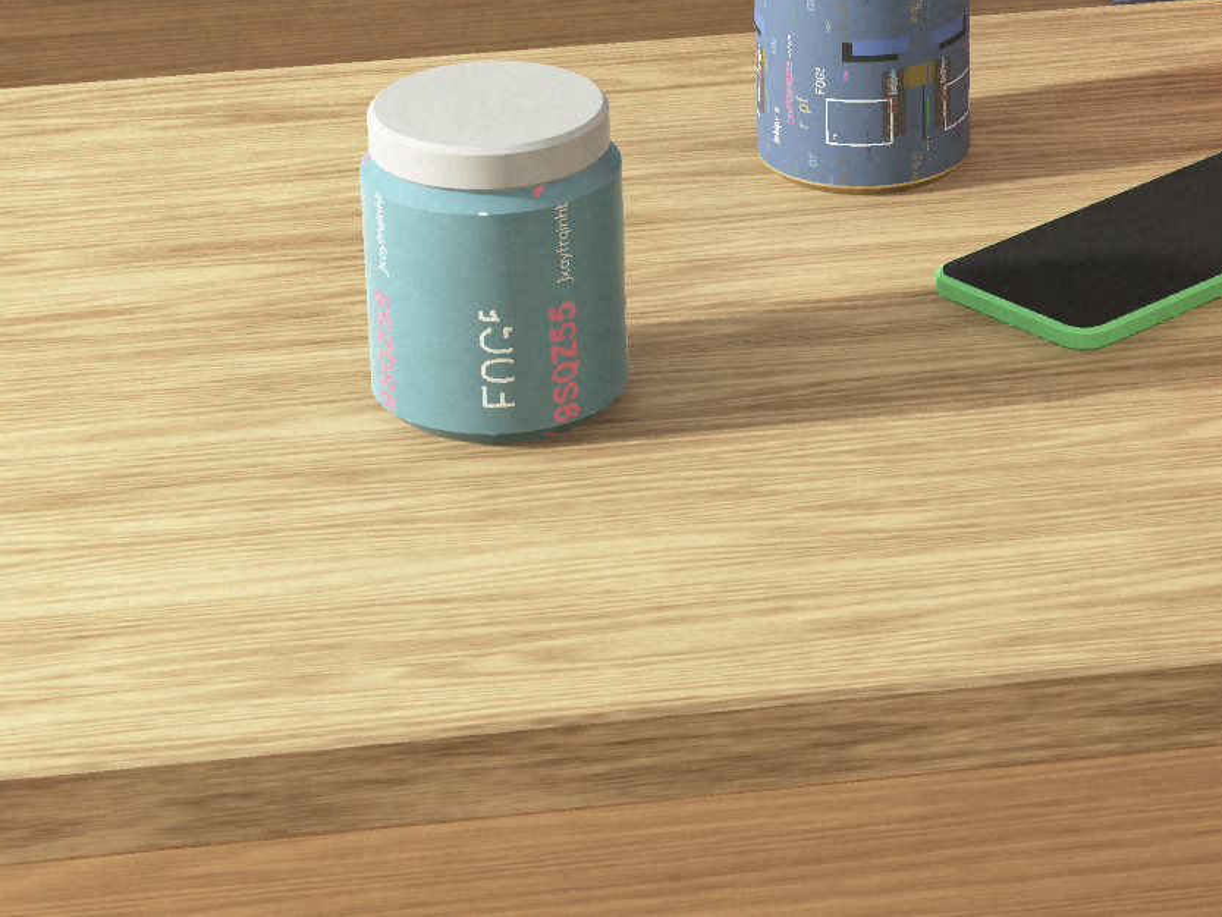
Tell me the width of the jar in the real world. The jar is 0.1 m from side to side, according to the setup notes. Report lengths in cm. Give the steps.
True size = 10.0 cm (your figure)
No estimate is needed, so the answer is 10.0 cm.
